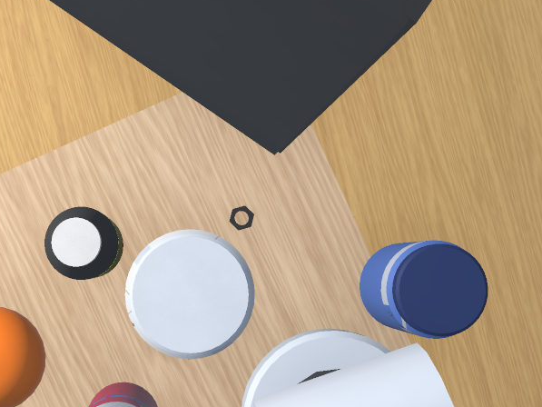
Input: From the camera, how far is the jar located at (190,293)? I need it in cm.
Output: The depth is 80.3 cm.
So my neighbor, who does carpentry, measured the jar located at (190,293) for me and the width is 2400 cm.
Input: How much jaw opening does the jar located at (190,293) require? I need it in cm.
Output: Roughly 8.4 cm. The 2400 cm figure must have the wrong number or unit.
